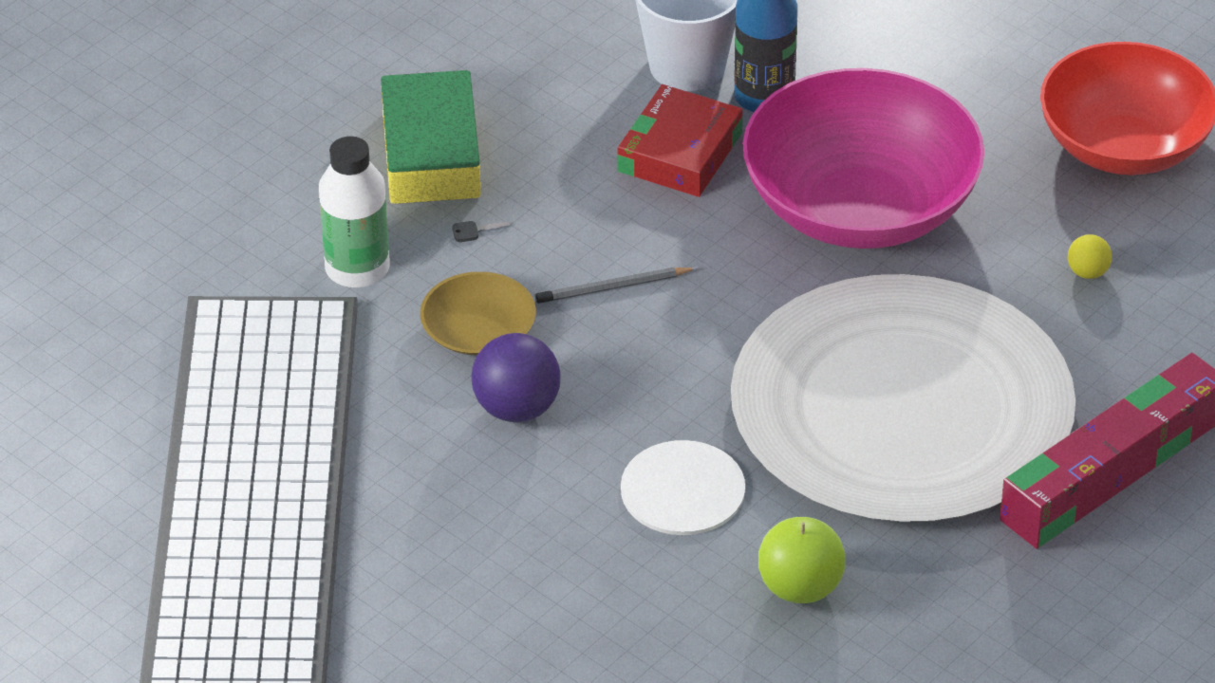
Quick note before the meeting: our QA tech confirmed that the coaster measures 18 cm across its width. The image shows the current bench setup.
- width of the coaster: 18 cm.
